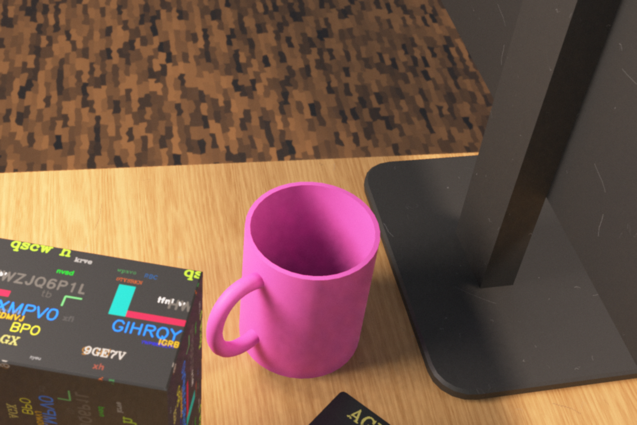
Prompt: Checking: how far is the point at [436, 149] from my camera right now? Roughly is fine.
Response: Around 85 inches

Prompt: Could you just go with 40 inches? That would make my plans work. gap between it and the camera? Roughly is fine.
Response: Around 85 inches

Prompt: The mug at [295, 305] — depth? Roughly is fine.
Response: Around 21 inches

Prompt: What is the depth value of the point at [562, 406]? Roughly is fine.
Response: Around 24 inches

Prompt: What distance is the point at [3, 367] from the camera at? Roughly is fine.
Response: Around 15 inches

